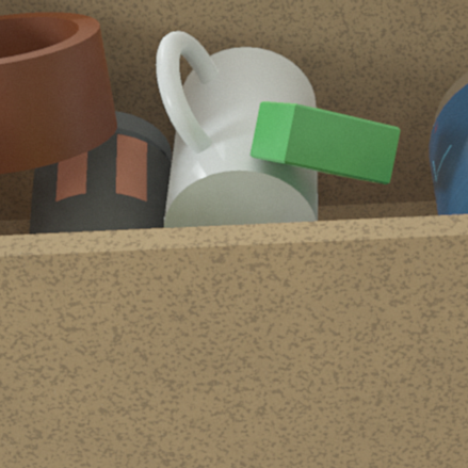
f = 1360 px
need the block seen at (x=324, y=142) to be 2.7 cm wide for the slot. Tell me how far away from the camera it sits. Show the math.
Actual size ≈ 2.6 cm
Opposite edges: (318, 171), (331, 112)
Size in pixels = √((331 − 318)² + (171 − 112)²) = 60 px
Depth = focal length × actual size ÷ size in pixels = 1360 × 2.6 ÷ 60 = 58.9 cm
